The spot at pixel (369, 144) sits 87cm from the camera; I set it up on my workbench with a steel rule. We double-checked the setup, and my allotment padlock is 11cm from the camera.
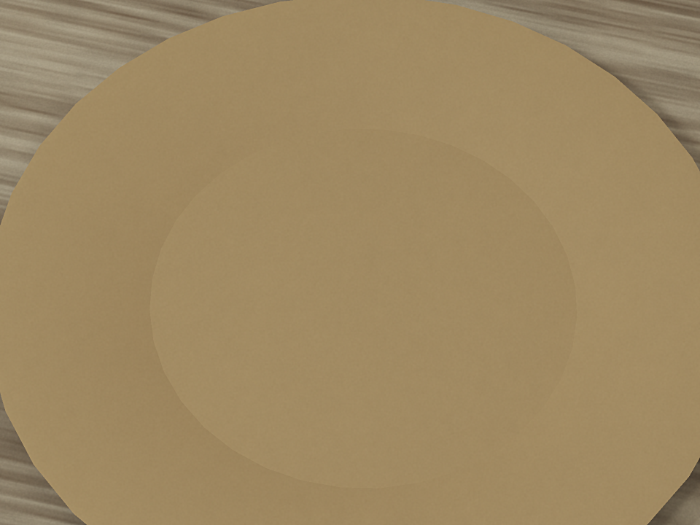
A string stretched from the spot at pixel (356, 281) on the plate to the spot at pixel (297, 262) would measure 3cm.
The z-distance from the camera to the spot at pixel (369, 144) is 87cm.
